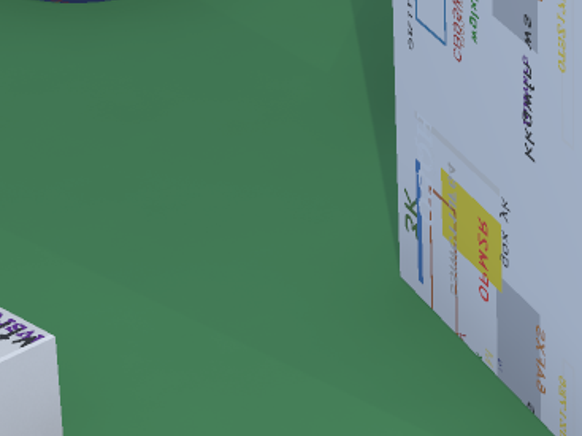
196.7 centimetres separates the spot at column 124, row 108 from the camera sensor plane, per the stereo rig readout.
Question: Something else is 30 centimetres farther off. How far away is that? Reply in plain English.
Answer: It works out to 226.7 centimetres.

